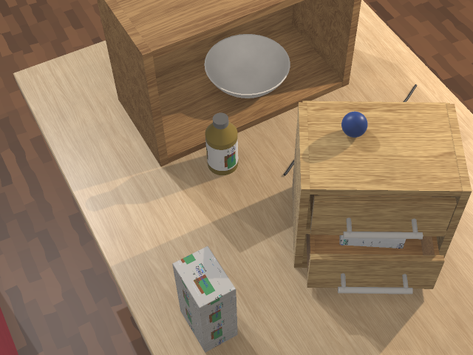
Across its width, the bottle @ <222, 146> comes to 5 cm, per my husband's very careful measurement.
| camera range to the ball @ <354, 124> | 100 cm |
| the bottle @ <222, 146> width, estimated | 5 cm |
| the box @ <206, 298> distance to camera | 95 cm |
